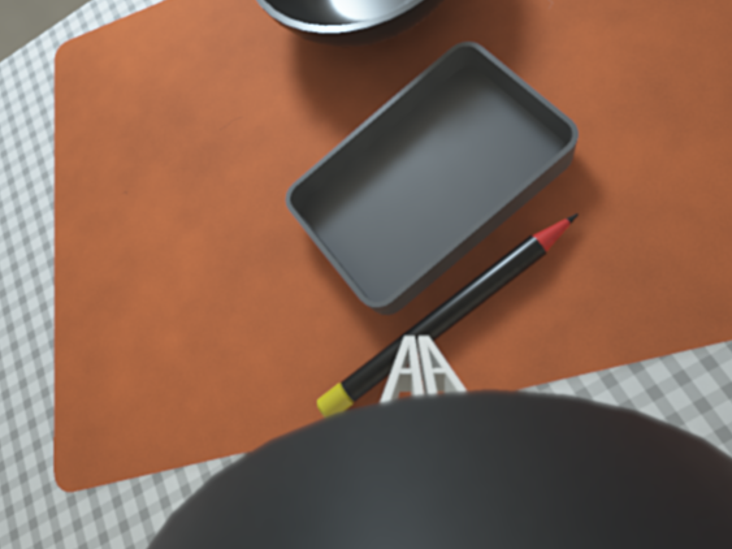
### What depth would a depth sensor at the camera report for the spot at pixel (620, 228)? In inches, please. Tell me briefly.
About 7.8 inches.

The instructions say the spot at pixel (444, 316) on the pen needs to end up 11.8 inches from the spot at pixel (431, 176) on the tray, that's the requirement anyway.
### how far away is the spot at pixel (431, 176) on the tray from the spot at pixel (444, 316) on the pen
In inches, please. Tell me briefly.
I'd say 2.6 inches.

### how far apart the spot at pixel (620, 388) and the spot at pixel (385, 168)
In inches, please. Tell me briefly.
Somewhere around 5.2 inches.

